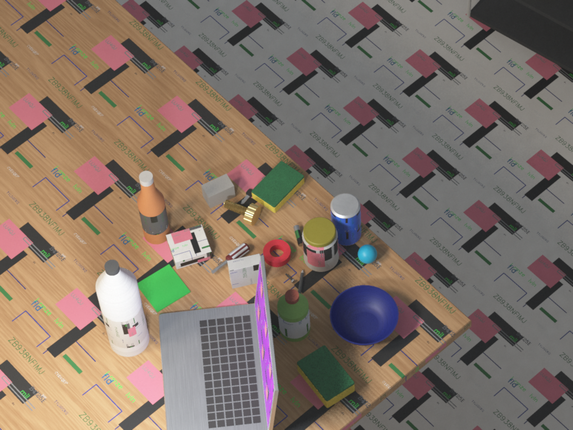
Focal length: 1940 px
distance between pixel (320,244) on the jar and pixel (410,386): 94cm
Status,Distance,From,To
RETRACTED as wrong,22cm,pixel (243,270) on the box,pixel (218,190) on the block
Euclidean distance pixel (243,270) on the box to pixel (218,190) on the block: 23cm
